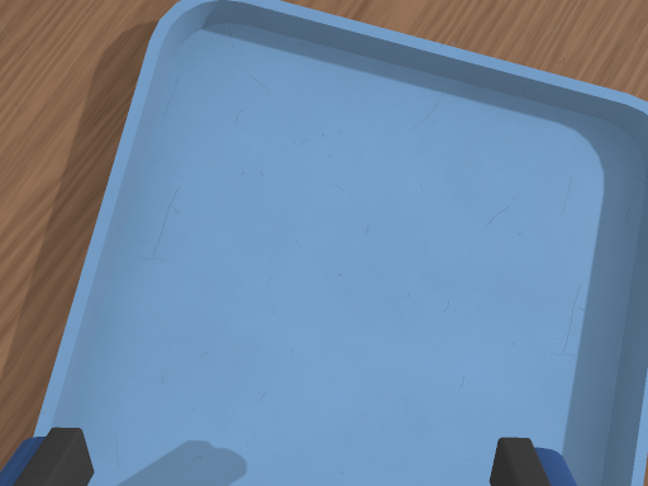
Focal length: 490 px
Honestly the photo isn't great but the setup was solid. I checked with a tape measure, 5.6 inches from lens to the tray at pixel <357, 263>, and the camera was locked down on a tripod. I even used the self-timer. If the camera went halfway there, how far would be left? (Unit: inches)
2.8 inches
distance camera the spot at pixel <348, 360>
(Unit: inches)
~5.5 inches
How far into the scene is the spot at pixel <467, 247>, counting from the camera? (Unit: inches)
~5.7 inches
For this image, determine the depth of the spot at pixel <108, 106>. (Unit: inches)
~5.7 inches
